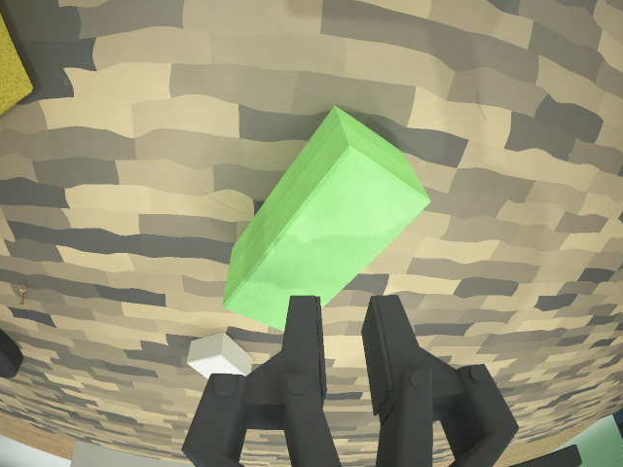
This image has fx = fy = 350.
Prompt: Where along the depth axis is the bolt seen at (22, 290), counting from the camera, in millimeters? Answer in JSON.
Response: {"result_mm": 174}

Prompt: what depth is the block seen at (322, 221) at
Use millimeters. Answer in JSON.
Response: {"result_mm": 109}

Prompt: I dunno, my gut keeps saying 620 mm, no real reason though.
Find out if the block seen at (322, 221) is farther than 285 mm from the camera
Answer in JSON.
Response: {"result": false}

